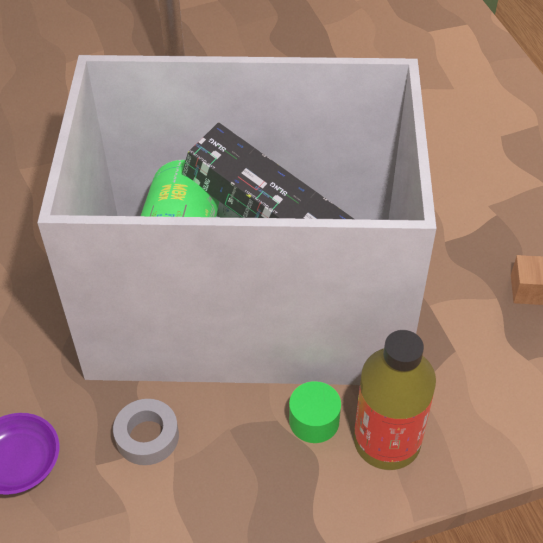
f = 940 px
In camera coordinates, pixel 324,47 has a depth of 119 cm.
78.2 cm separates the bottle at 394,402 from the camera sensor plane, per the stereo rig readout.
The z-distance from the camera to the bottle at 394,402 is 78.2 cm.
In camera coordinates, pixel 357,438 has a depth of 86.6 cm.
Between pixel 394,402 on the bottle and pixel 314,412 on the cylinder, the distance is 11 cm.
